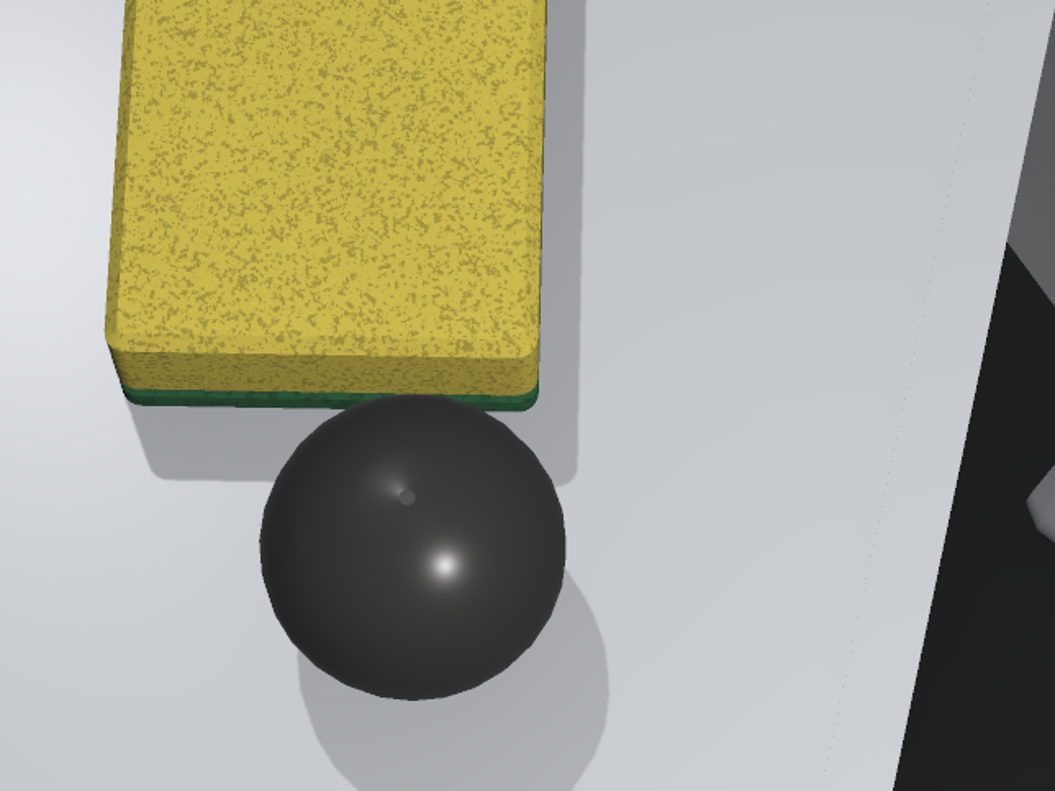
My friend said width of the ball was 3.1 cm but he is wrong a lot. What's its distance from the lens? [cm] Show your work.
Physical span ~ 4.2 cm
Endpoints: (304, 655), (520, 439)
Span in the image = sqrt((520 - 304)**2 + (655 - 439)**2) = 305 px
Focal length ~ 3600 px
Distance from the camera = focal length * physical span / span in the image = 3600 * 4.2 / 305 = 49.6 cm
